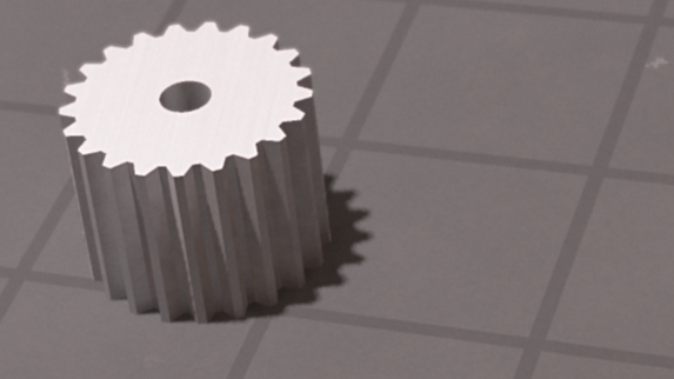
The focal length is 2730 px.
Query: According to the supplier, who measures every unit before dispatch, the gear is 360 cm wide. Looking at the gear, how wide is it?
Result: About 2.8 cm, going by the photo. Is 360 cm a typo?
